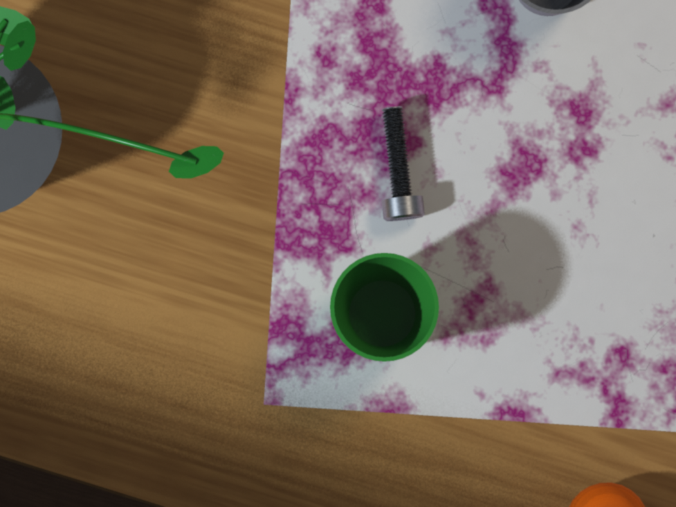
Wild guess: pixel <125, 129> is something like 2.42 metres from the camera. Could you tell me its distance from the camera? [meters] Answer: 2.86 metres
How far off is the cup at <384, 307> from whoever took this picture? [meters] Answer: 2.85 metres
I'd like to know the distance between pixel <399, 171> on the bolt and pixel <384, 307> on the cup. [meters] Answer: 0.1 metres
